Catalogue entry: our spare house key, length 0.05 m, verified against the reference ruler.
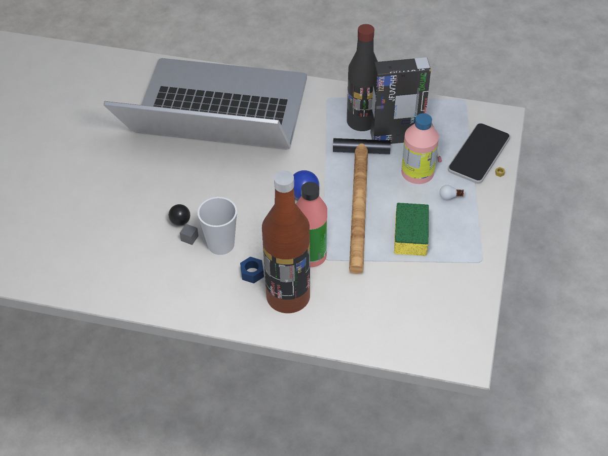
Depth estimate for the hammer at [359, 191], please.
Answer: It's roughly 1.9 m from the lens.
